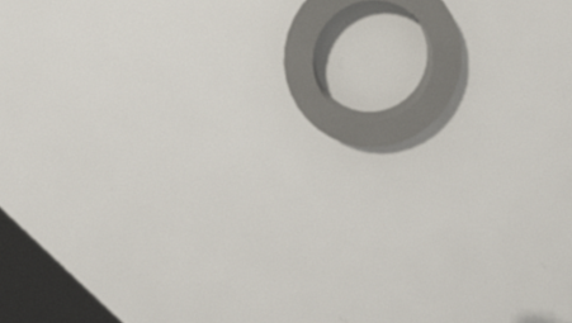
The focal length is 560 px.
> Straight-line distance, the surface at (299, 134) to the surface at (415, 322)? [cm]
18.2 cm
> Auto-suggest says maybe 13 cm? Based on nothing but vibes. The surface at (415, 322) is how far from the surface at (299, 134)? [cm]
18.2 cm
